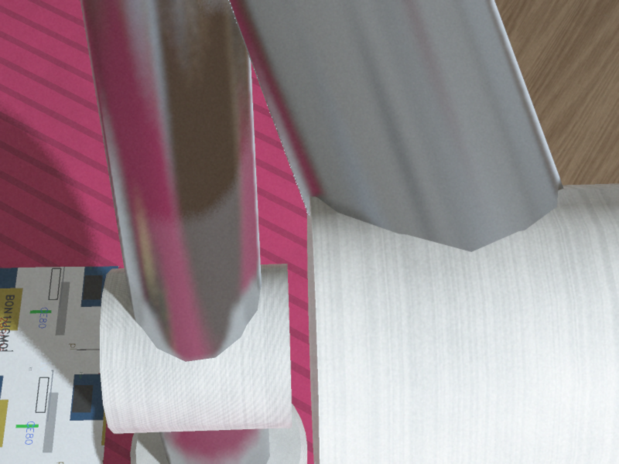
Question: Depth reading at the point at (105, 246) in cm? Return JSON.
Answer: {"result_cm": 85.2}

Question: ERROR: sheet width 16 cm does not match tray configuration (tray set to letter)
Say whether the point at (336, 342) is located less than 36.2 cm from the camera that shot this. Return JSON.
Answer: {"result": true}

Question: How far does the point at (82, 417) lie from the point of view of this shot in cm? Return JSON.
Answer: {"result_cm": 77.9}

